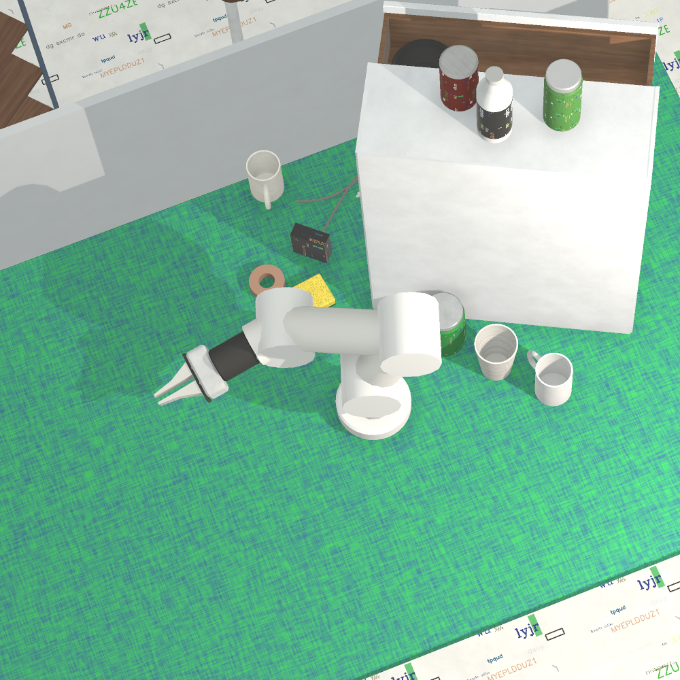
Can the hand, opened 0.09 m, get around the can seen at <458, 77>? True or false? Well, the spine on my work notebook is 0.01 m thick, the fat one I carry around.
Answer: true
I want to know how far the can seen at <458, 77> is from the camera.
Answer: 4.18 m or so.
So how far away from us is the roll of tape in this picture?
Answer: I'd estimate 4.89 m.
